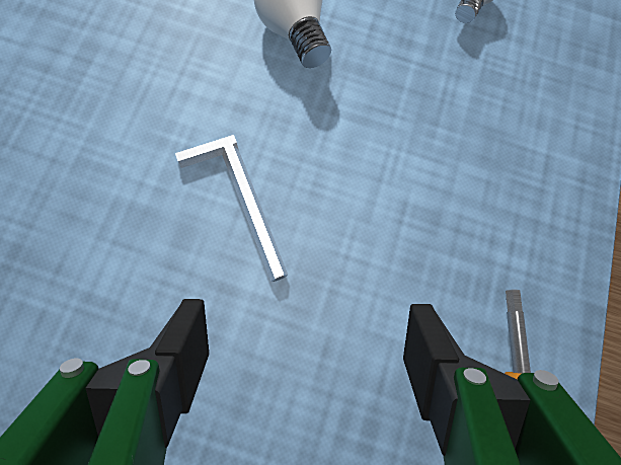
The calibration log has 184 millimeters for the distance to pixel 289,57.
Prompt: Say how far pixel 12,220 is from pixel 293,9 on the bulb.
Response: About 138 millimeters

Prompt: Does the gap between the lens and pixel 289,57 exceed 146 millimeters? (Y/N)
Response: Y

